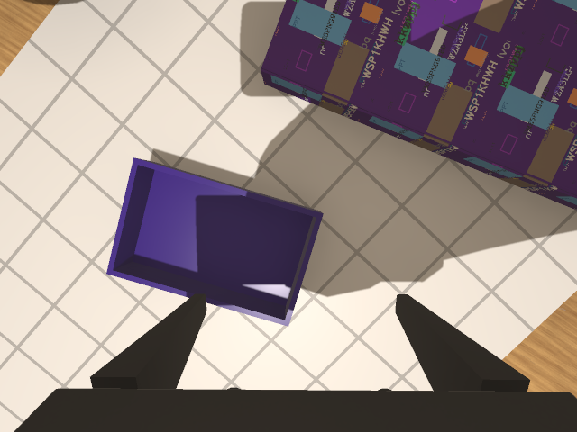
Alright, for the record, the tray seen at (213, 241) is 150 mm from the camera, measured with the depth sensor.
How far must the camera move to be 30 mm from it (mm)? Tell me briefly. It works out to 120 mm.
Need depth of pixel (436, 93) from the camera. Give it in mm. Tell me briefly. That's 127 mm.
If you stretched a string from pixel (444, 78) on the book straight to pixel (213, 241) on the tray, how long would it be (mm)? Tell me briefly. I get 142 mm.
